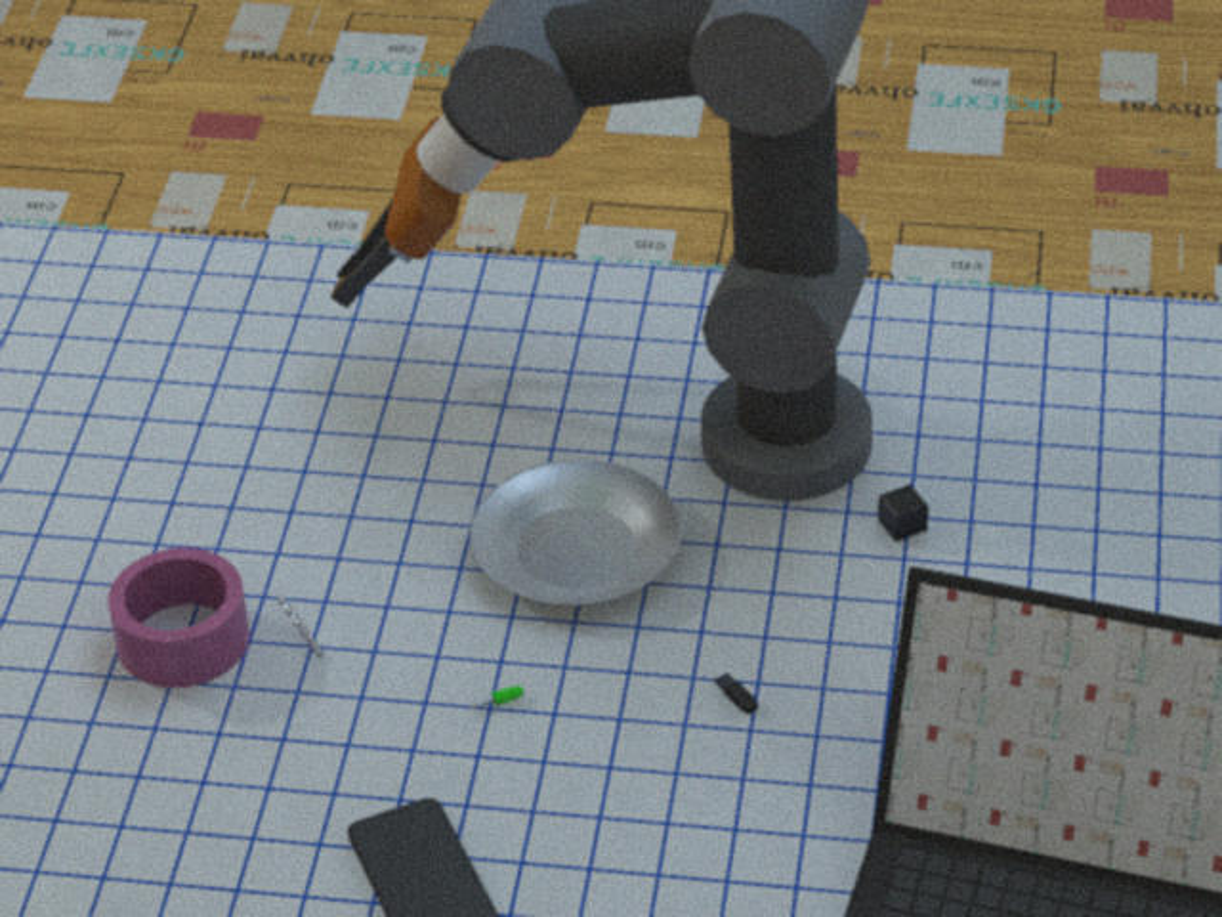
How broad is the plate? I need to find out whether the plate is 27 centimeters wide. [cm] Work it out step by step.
Depth ~ 241.9 cm
Endpoints: (470, 531), (680, 531)
Size in pixels = 680 - 470 = 210 px
Focal length ~ 3190 px
Actual size = depth * size in pixels / focal length = 241.9 * 210 / 3190 = 15.9 cm
